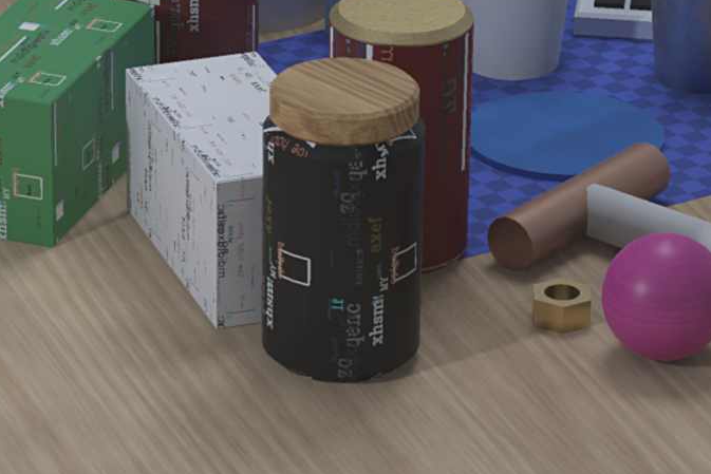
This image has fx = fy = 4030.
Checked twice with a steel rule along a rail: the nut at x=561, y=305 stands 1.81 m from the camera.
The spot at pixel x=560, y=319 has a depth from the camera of 1.81 m.
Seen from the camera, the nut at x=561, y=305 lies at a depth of 1.81 m.
